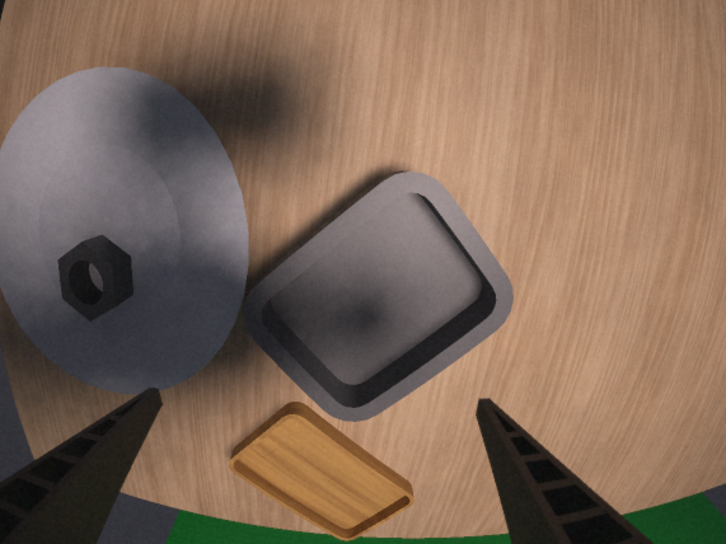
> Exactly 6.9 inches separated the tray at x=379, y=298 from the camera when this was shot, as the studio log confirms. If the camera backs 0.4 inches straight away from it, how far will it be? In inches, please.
Going by the figure you gave, it's 7.3 inches.
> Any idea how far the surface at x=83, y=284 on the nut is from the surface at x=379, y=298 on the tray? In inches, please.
5.7 inches
